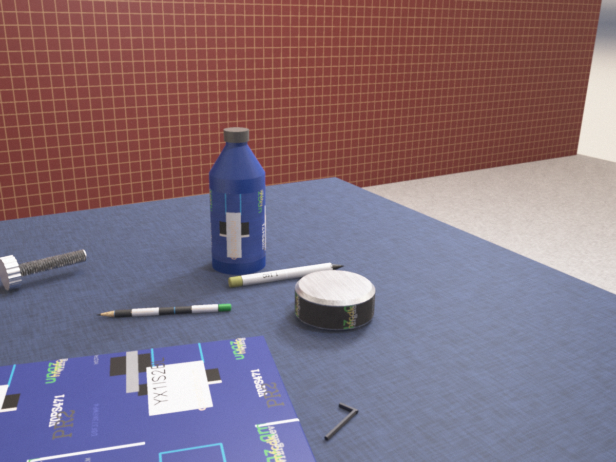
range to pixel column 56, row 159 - 313 cm
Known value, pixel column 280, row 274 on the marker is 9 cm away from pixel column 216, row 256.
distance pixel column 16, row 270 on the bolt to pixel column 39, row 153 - 275 cm
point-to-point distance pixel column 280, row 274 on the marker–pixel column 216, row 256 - 9 cm
